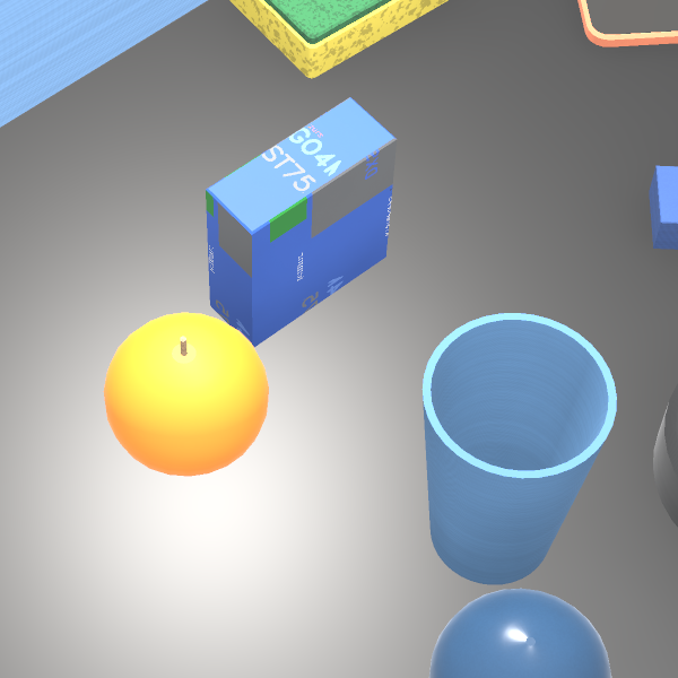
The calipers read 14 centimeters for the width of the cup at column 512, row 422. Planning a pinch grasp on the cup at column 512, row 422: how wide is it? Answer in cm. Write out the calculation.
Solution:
Actual span = 14.0 cm (your figure)
Answer: 14.0 cm
